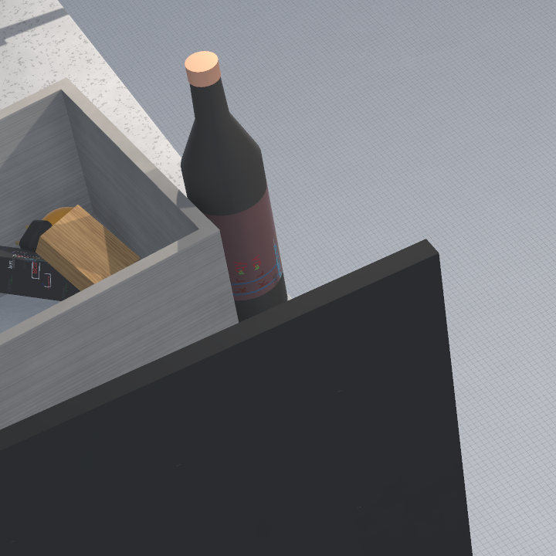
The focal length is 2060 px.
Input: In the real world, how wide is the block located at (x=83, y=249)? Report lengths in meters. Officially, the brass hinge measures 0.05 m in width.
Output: roughly 0.07 m
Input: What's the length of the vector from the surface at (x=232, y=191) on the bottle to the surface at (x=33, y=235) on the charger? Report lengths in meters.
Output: roughly 0.24 m
